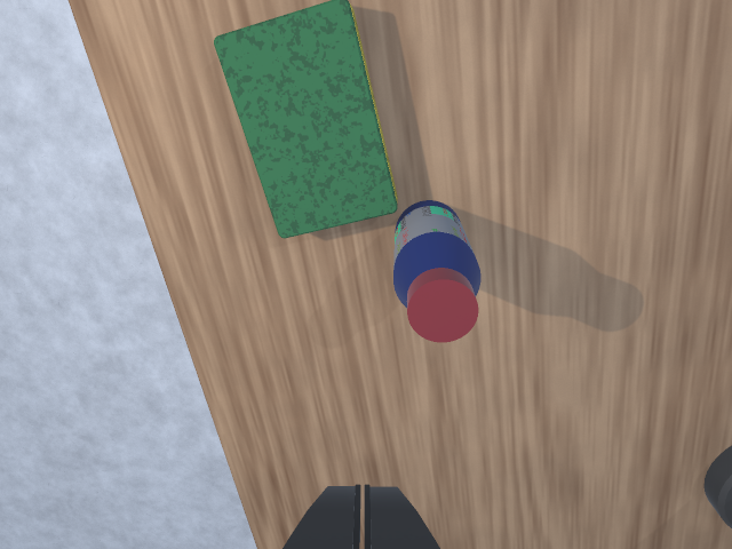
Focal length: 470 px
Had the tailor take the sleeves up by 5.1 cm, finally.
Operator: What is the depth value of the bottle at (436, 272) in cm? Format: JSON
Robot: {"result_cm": 19.9}
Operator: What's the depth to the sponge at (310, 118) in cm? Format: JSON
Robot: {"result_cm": 25.2}
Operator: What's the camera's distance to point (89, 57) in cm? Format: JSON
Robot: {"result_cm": 27.4}
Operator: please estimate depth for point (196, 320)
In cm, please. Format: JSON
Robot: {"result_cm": 33.8}
